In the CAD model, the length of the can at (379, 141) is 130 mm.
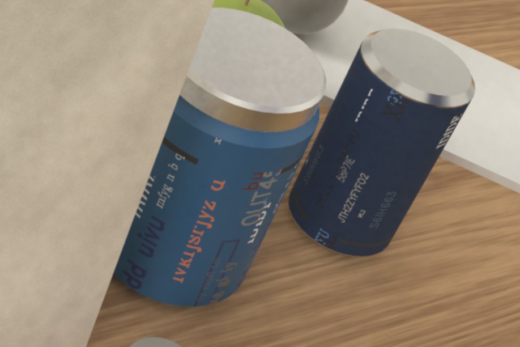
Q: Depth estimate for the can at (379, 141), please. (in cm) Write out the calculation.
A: Actual size: about 13.0 cm (as stated)
Opposite edges: (327, 249), (432, 38)
Size in the image = sqrt((432 - 327)^2 + (249 - 38)^2) = 236 px
Focal length: about 1140 px
Distance from the camera = focal length * actual size / size in the image = 1140 * 13.0 / 236 = 62.8 cm
